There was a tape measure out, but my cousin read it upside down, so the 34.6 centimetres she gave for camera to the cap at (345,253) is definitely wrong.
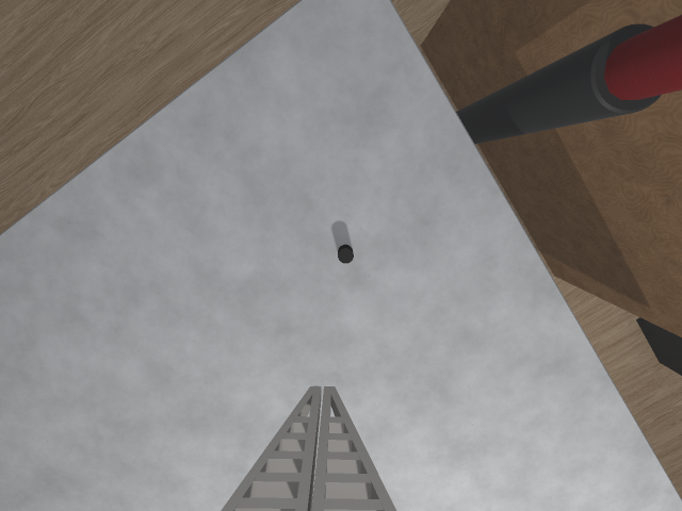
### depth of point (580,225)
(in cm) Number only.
102

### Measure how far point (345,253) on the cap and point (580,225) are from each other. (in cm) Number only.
87

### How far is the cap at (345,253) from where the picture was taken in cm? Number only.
44.2

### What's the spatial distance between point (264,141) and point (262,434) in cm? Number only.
39.3

